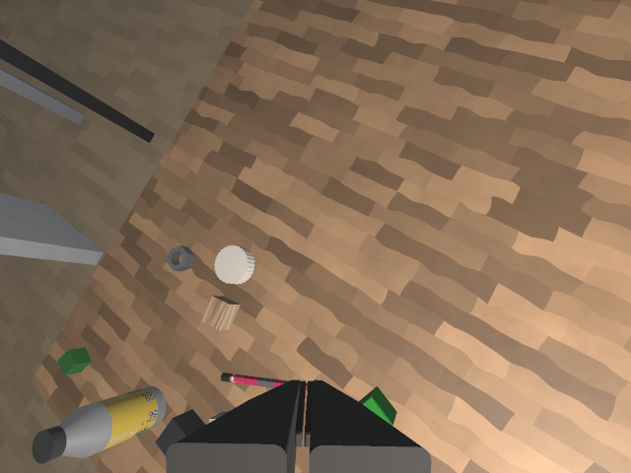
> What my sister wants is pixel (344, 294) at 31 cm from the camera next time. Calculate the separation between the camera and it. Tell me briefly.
Somewhere near 40 cm.
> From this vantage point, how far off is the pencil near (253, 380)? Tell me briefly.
41 cm from the camera.
